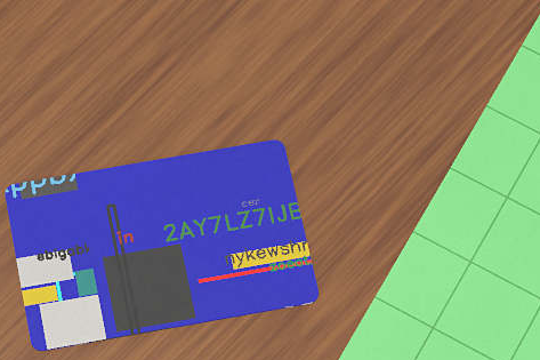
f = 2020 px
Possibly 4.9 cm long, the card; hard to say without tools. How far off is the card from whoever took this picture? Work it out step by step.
Actual size ≈ 8.5 cm
Opposite edges: (19, 269), (300, 219)
Size in the image = √((300 − 19)² + (269 − 219)²) = 285 px
Distance from the camera = focal length × actual size / size in the image = 2020 × 8.5 / 285 = 60.2 cm
